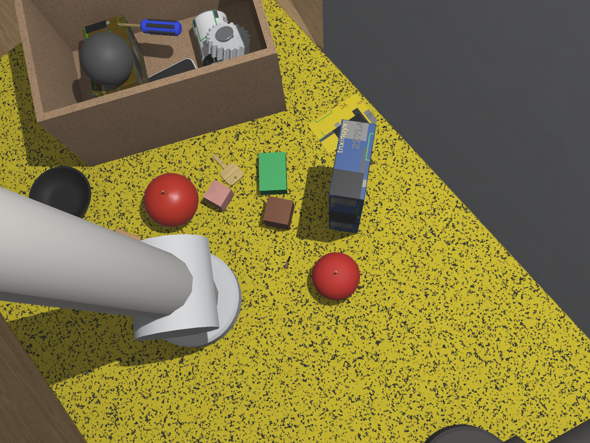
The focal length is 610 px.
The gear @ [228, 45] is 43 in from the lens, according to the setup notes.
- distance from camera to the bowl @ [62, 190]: 45.9 in
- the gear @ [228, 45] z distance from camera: 43 in
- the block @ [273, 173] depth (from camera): 44.3 in
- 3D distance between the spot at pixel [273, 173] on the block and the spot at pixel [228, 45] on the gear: 9.5 in
